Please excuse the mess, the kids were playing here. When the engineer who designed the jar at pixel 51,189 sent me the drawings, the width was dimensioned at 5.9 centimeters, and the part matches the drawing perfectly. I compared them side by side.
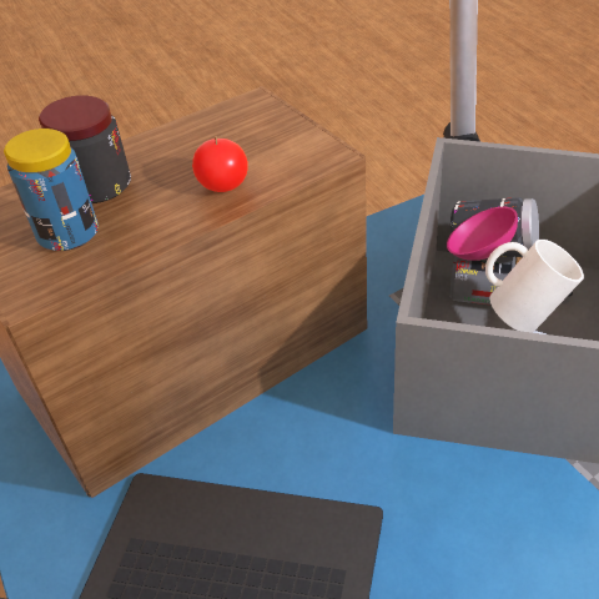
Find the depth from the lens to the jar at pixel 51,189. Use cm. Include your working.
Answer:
Physical span ≈ 5.9 cm (as stated)
Edges: (20, 199), (83, 178)
Span in the image = √((83 − 20)² + (199 − 178)²) = 66 px
Focal length ≈ 760 px
Depth = focal length × physical span / span in the image = 760 × 5.9 / 66 = 67.9 cm
